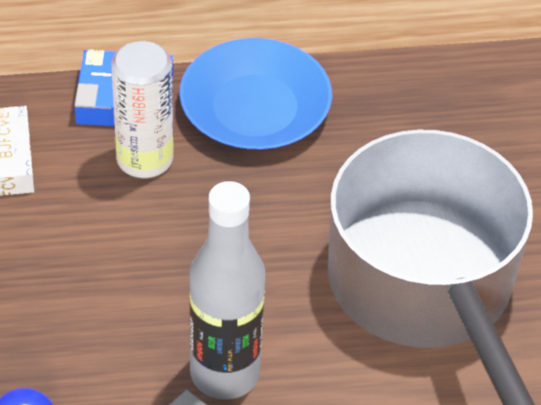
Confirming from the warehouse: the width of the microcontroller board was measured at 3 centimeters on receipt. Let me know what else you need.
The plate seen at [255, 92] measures 14 centimeters across.
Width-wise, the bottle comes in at 6 centimeters.
